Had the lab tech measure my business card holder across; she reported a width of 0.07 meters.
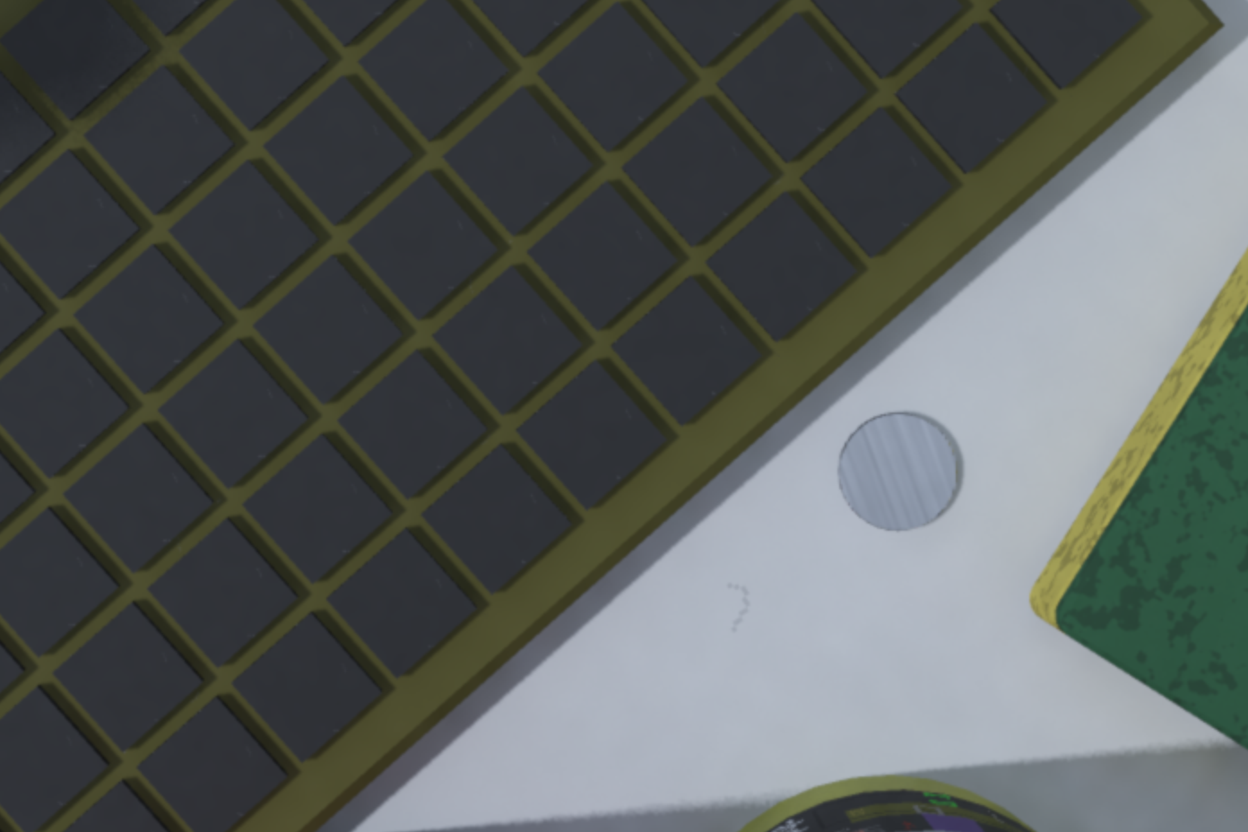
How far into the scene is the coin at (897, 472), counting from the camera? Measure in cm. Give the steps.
Physical size ≈ 1.8 cm
Endpoints: (838, 471), (956, 471)
Size in pixels = 956 - 838 = 118 px
Focal length ≈ 3410 px
Depth = focal length × physical size / size in pixels = 3410 × 1.8 / 118 = 52.0 cm
